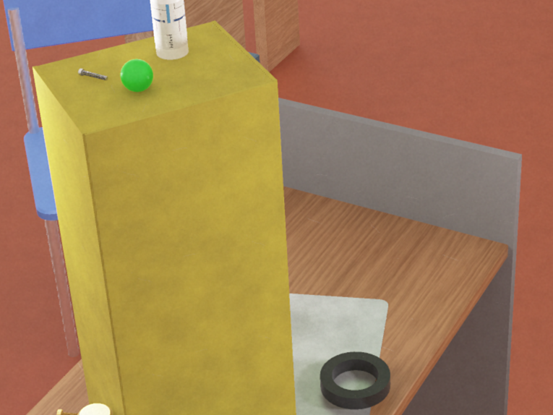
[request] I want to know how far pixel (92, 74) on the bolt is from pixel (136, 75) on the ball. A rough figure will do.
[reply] approx. 0.1 m
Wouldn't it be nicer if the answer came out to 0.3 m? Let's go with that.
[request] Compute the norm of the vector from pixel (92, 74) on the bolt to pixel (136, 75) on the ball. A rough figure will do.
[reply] approx. 0.1 m
